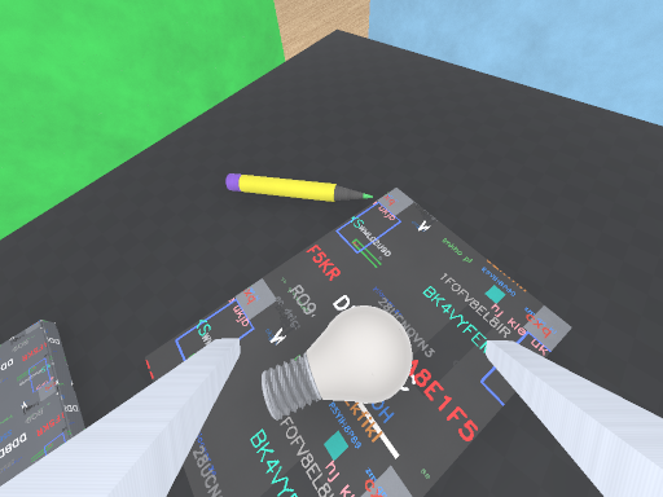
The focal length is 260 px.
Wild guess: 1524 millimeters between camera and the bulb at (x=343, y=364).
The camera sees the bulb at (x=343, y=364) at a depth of 127 millimeters.
